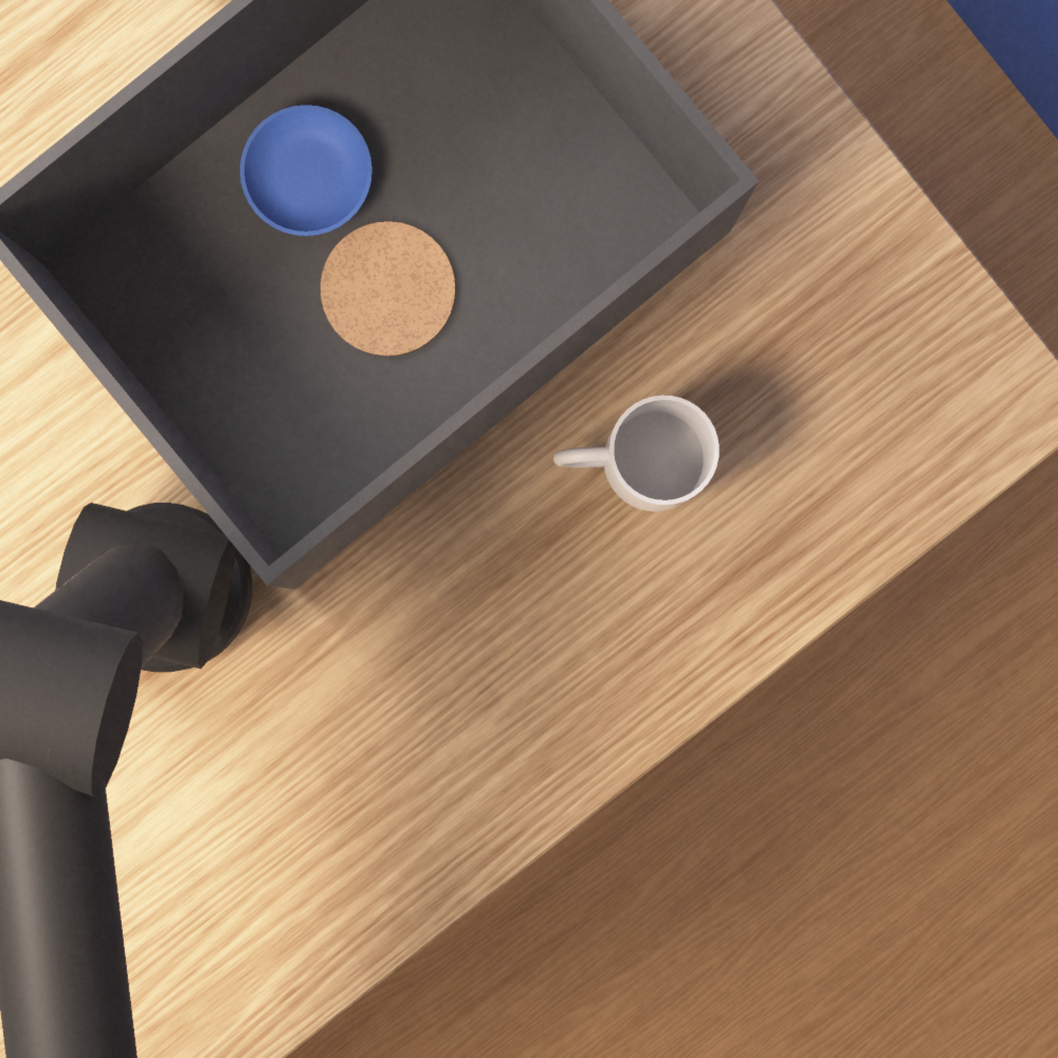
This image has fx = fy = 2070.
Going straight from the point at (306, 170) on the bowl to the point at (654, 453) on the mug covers 1 foot.
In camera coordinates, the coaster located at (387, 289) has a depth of 4.8 feet.
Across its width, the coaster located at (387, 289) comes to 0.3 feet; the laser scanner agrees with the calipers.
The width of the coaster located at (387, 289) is 0.3 feet.
